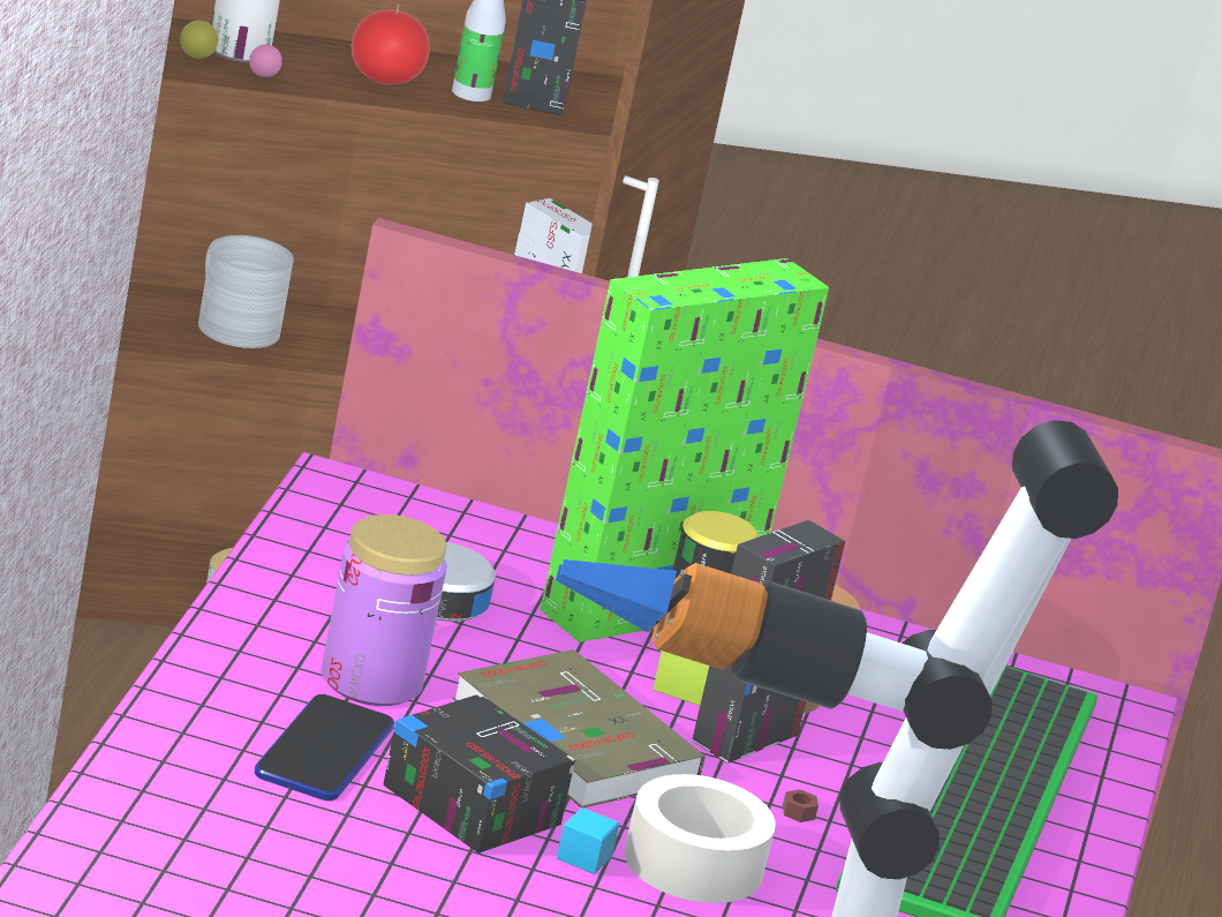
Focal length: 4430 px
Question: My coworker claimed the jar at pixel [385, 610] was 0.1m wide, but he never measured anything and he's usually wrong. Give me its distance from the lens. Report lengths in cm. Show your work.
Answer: True size ~ 8.2 cm
Endpoints: (334, 600), (435, 620)
Size in pixels = sqrt((435 - 334)**2 + (620 - 600)**2) = 103 px
Distance from the camera = focal length * true size / size in pixels = 4430 * 8.2 / 103 = 352.7 cm
